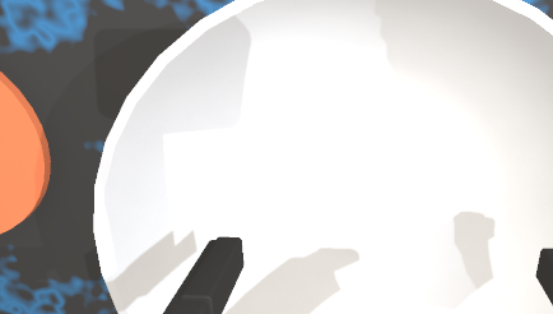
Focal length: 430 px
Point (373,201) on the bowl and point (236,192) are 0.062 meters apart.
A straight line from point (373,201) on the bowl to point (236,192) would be 0.062 meters long.
